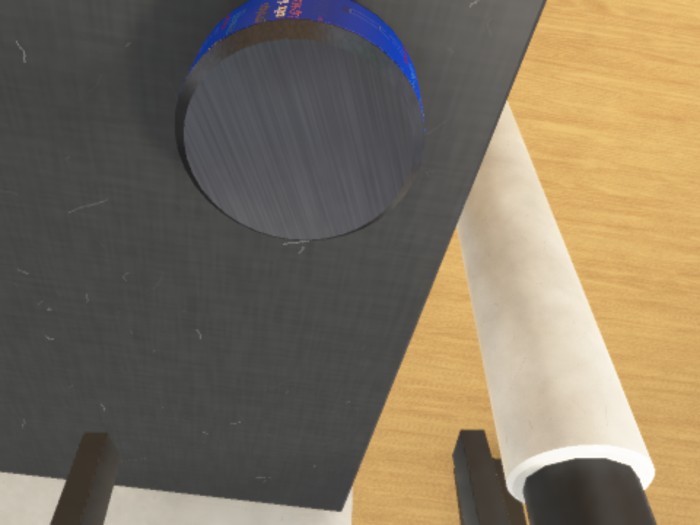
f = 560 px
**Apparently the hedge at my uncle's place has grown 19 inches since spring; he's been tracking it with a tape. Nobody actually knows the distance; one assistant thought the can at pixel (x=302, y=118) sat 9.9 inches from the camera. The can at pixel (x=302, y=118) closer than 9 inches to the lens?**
Yes.

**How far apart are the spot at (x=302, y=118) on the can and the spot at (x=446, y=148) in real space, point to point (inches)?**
2.8

